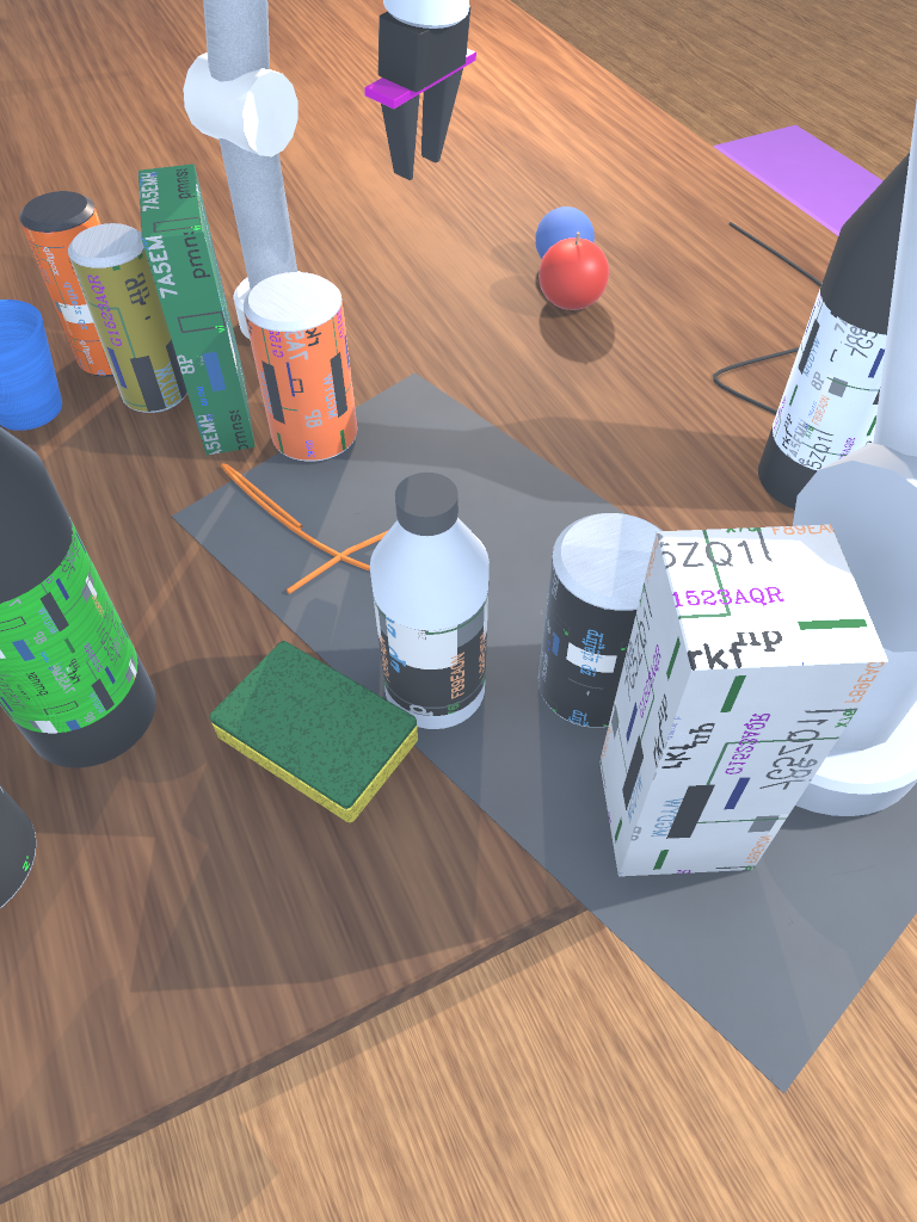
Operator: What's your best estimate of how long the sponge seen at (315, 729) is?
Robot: 10.4 centimetres.
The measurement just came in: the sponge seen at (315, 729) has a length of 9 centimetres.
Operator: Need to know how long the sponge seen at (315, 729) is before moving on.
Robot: 9 centimetres.
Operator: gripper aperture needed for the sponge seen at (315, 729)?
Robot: 6 centimetres.
